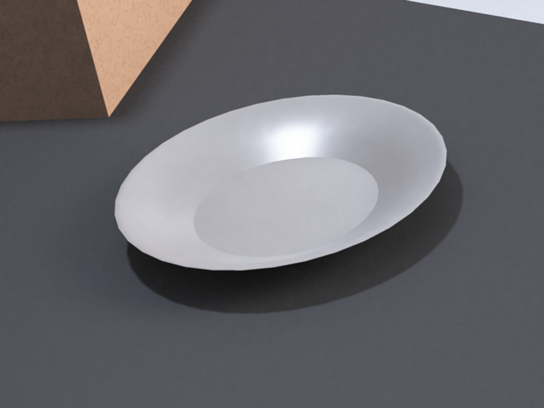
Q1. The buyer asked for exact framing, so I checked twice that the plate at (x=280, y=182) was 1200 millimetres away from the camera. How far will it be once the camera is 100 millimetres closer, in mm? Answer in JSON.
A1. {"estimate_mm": 1100}

